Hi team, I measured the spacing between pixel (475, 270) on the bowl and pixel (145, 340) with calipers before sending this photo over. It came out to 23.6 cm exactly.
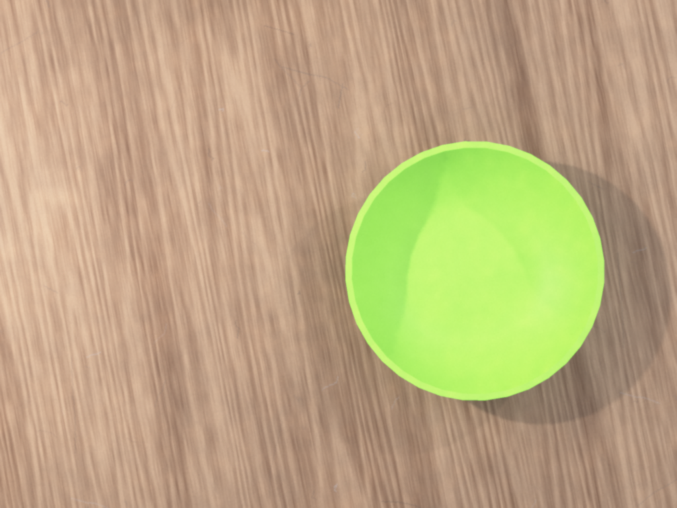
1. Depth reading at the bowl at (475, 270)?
63.5 cm
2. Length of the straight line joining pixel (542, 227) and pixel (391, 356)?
13.9 cm
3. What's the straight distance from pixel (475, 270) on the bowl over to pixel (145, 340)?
23.6 cm
